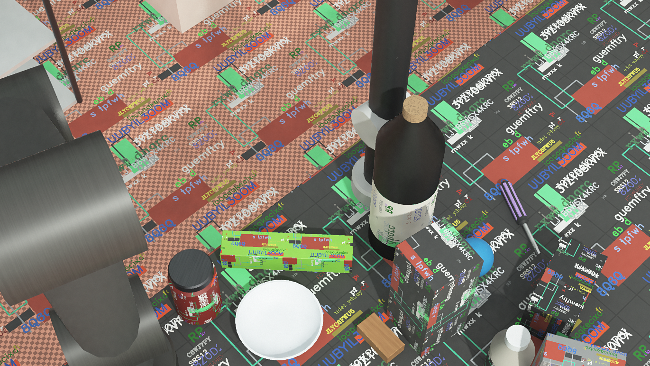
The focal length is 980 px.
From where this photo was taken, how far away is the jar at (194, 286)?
125.3 cm

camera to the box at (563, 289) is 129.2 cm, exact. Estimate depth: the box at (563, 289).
129.2 cm

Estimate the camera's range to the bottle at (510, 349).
120.3 cm

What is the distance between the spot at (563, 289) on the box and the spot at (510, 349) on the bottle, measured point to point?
13.9 cm

